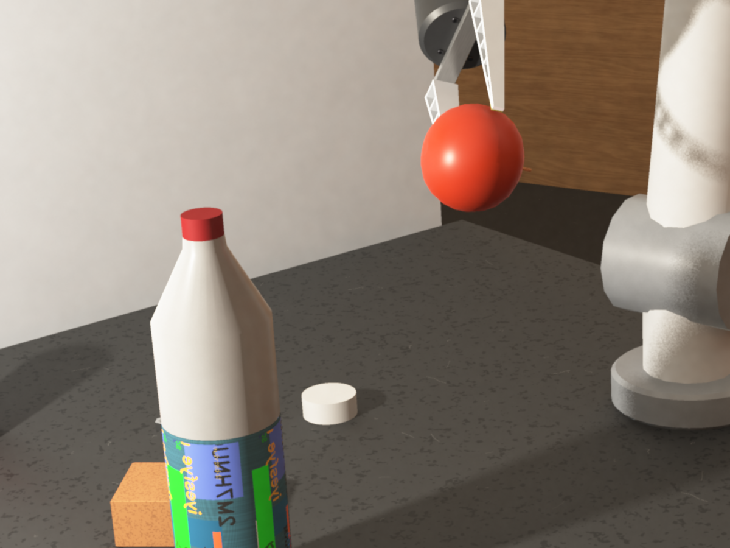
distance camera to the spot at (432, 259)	2.09 m.
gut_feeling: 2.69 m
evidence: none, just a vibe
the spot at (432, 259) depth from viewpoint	2.09 m.
